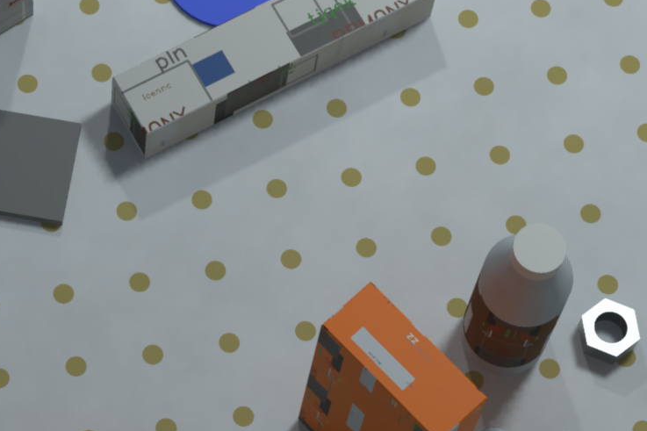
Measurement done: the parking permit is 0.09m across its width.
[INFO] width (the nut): 0.04m
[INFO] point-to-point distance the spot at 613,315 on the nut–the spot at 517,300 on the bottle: 0.13m
